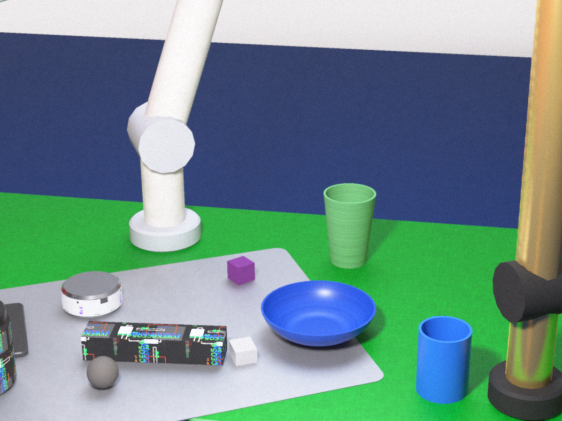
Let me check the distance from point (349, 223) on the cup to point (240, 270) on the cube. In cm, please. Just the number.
18
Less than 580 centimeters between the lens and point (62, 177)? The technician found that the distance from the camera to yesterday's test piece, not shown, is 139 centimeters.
yes
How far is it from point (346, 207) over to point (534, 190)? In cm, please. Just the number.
46
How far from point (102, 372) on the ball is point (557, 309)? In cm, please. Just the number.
56
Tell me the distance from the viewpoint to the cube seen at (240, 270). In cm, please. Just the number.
162
